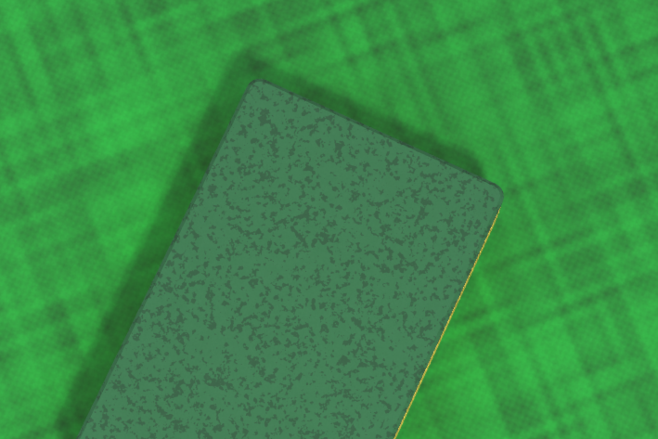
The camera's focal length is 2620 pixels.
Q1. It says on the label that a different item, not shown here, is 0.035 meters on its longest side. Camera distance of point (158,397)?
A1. 0.649 meters

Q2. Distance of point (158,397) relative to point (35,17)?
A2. 0.115 meters

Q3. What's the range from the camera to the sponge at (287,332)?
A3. 0.653 meters

